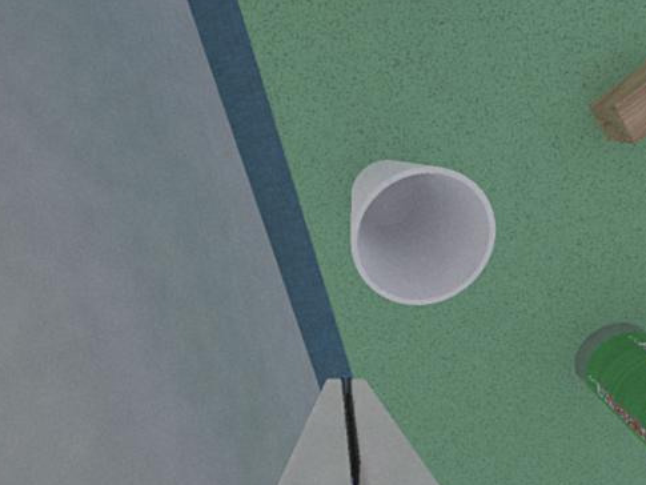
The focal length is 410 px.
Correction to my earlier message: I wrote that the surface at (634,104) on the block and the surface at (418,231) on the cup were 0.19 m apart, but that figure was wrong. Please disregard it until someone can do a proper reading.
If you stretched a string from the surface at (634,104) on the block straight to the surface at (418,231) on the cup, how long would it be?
approx. 0.164 m
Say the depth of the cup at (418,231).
approx. 0.292 m
